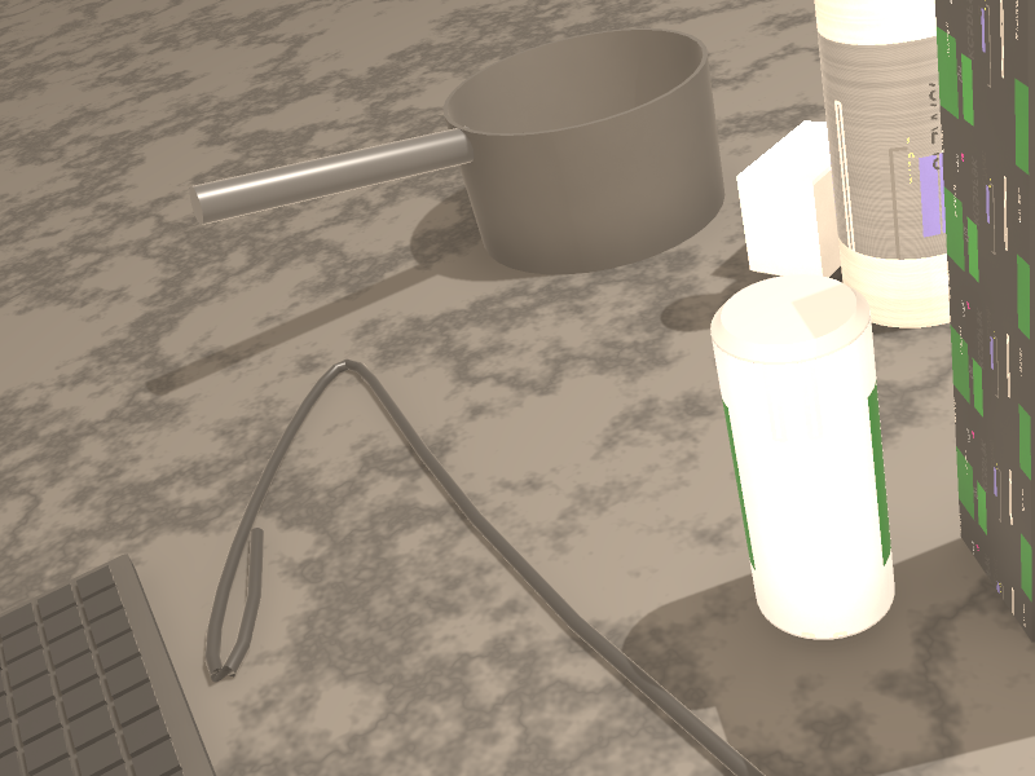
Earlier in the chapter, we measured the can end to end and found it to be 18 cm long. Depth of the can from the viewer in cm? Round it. The camera is 53 cm from the can.
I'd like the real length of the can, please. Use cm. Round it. Based on your figure, 18 cm.
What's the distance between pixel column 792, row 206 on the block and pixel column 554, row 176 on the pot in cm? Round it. It comes to 18 cm.
